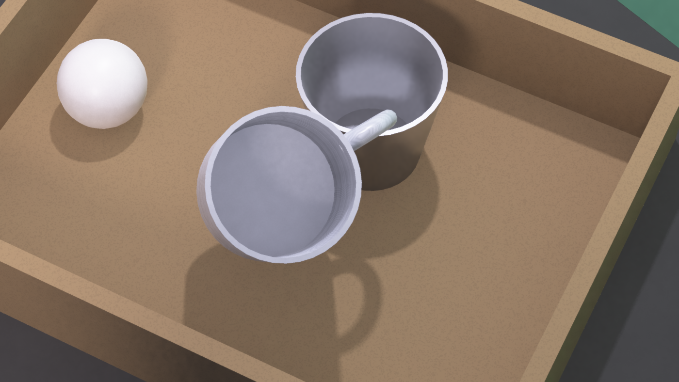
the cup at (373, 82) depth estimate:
40 inches
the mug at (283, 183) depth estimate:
37 inches
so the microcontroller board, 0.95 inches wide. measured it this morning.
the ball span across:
2 inches
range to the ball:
39 inches
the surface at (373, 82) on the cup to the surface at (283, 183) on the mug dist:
5 inches
